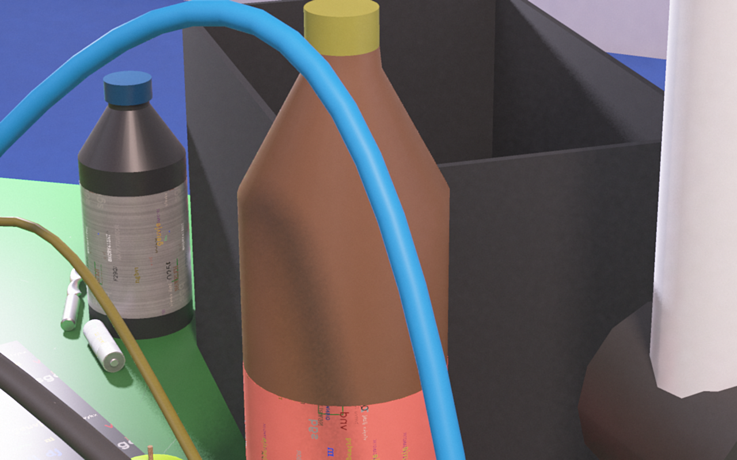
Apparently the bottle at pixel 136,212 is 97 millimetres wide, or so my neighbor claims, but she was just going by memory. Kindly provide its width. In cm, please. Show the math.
Distance from the camera ≈ 113.2 cm
Opposite edges: (81, 208), (188, 202)
Span in the image = sqrt((188 - 81)^2 + (208 - 202)^2) = 107 px
Focal length ≈ 1800 px
Actual span = distance from the camera * span in the image / focal length = 113.2 * 107 / 1800 = 6.7 cm
